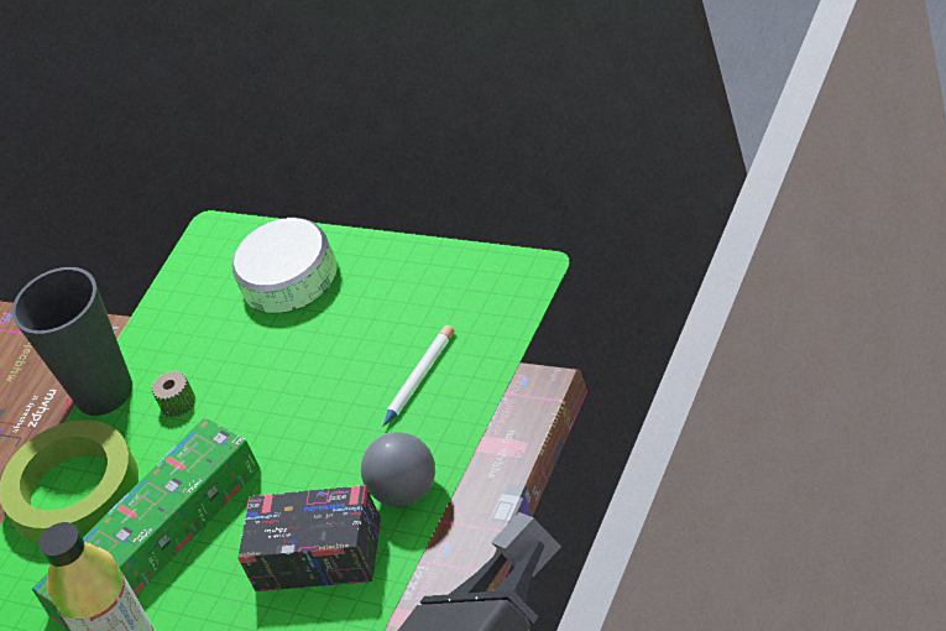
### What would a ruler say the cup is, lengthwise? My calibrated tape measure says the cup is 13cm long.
13cm

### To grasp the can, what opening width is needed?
9cm

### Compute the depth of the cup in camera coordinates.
202cm

